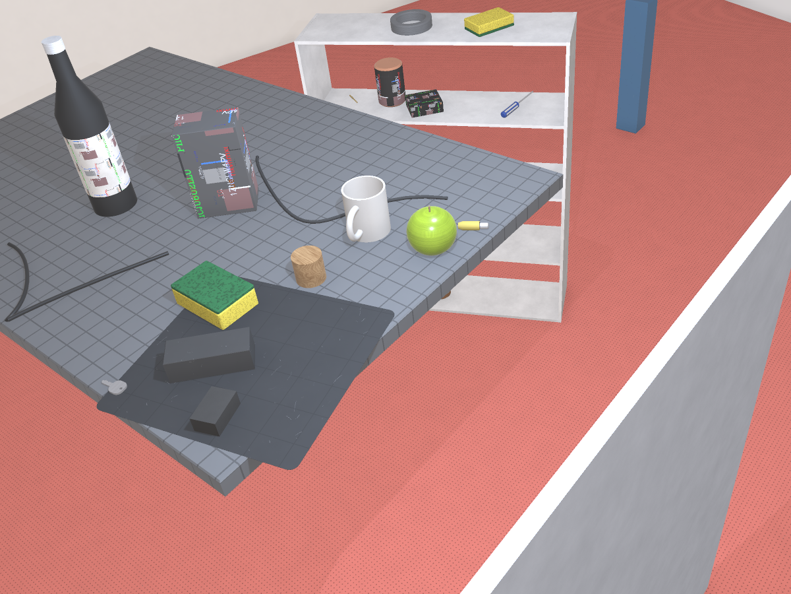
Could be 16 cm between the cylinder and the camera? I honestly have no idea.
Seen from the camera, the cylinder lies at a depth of 118.2 cm.
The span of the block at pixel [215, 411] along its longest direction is 6.1 cm.
